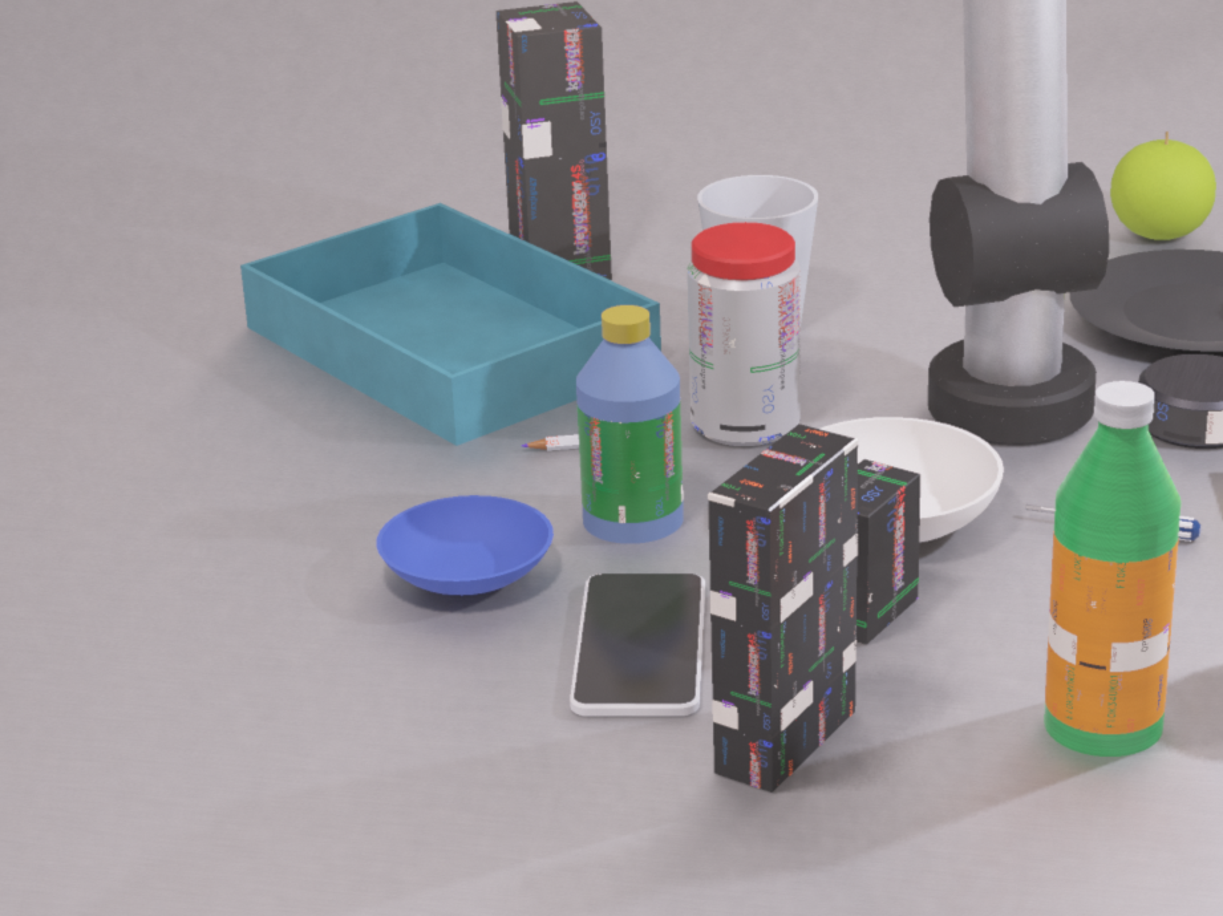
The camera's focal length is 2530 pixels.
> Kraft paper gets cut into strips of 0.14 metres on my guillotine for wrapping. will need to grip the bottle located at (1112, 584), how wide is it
roughly 0.07 metres
